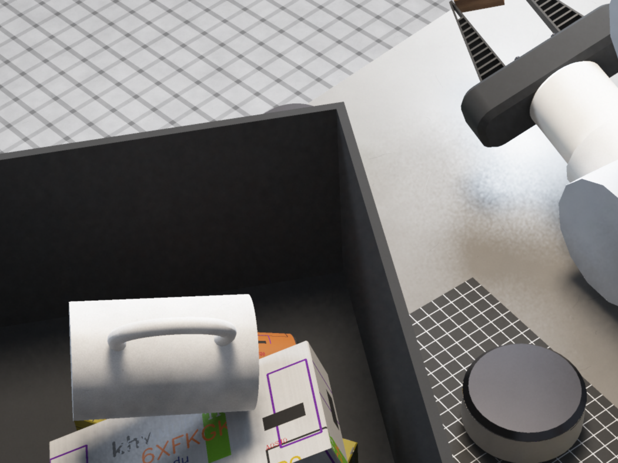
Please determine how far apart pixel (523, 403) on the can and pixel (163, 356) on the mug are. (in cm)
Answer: roughly 26.3 centimetres
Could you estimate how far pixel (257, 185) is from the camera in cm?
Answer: roughly 97.7 centimetres
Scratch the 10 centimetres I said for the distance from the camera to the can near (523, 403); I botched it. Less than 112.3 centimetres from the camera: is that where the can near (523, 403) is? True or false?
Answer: true
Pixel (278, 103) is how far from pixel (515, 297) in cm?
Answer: roughly 154 centimetres
